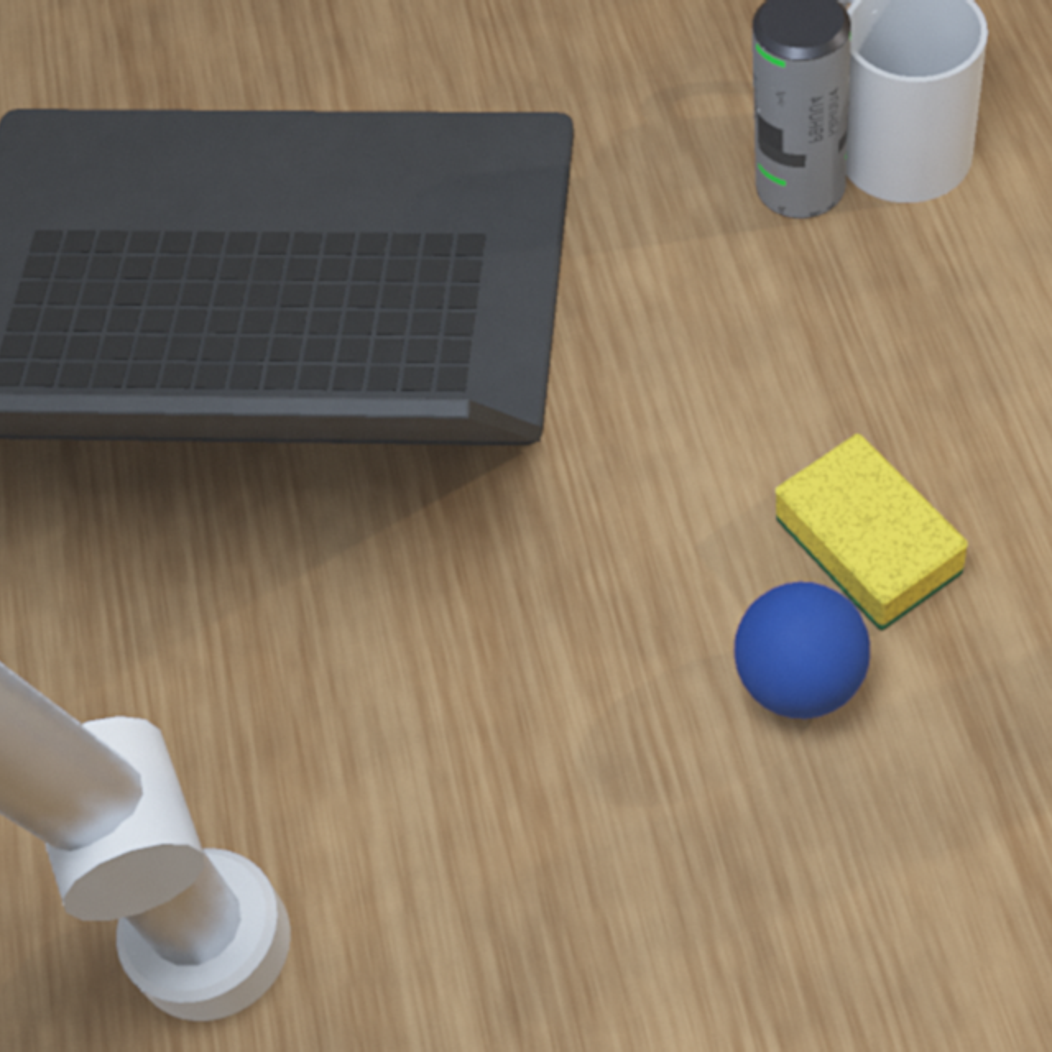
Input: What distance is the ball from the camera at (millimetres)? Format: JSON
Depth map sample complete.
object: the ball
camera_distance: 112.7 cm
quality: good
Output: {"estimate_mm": 1127}
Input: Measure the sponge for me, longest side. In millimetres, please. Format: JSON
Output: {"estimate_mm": 118}
